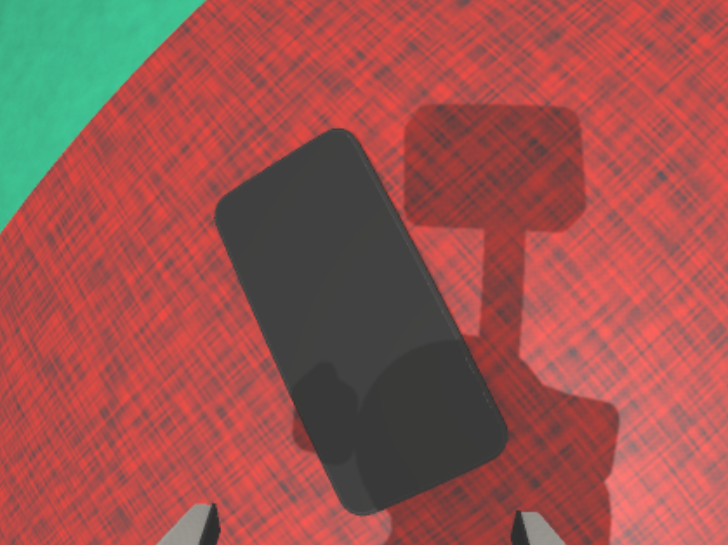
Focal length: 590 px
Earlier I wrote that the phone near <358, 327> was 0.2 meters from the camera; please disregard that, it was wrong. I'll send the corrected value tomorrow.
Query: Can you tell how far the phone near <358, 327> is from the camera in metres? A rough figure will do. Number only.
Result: 0.23
